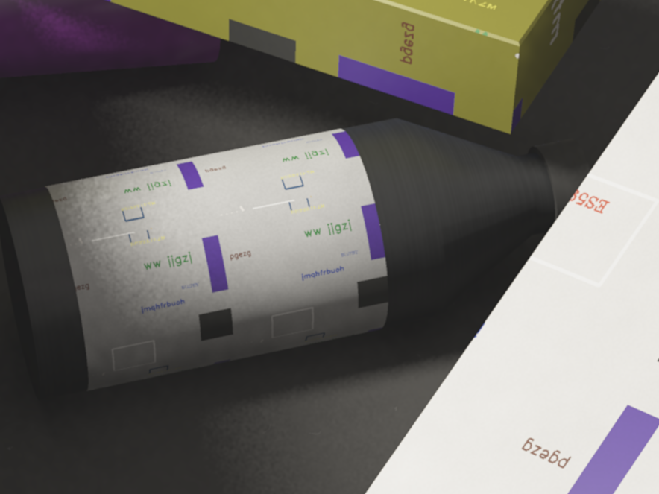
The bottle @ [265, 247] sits 31.4 inches from the camera.
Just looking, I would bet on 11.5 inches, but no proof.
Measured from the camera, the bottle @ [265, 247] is 31.4 inches away.
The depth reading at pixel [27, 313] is 31 inches.
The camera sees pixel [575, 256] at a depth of 29.9 inches.
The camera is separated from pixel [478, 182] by 32.3 inches.
